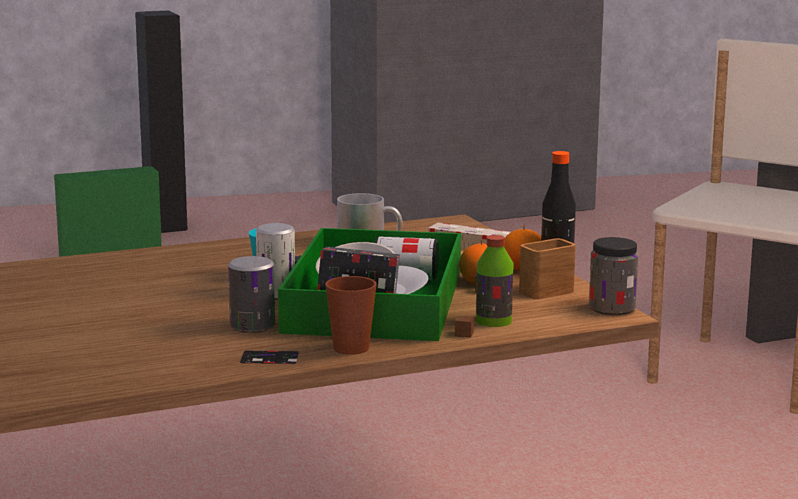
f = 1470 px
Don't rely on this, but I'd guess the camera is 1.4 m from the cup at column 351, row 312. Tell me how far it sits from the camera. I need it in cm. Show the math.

True size ≈ 12.6 cm
Edge pixels: (350, 276), (350, 354)
Size in the image = 354 - 276 = 78 px
Distance from the camera = focal length × true size / size in the image = 1470 × 12.6 / 78 = 237.5 cm
